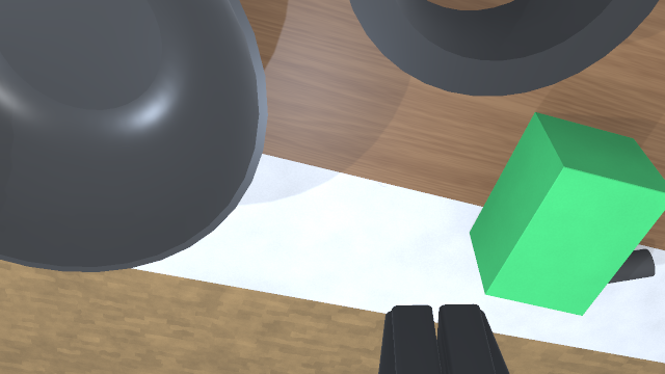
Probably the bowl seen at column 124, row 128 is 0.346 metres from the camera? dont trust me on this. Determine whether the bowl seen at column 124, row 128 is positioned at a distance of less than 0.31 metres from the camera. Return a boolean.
True
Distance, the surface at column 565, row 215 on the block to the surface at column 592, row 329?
0.139 metres.
